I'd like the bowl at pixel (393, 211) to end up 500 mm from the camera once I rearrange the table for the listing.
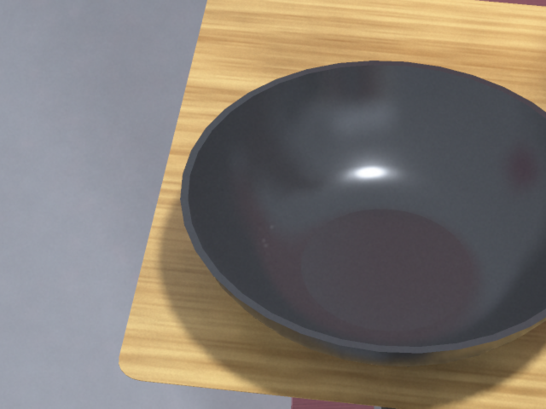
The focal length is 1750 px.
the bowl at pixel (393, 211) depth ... 726 mm
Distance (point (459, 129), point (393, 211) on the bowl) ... 45 mm
